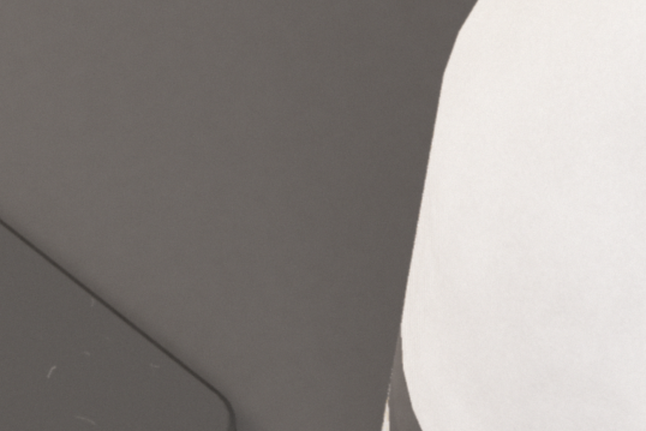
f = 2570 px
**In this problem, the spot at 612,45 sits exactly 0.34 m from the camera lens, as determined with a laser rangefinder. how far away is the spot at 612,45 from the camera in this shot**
0.34 m

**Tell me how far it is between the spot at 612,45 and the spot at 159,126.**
Around 0.301 m

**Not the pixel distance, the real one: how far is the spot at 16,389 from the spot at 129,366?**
Around 0.027 m

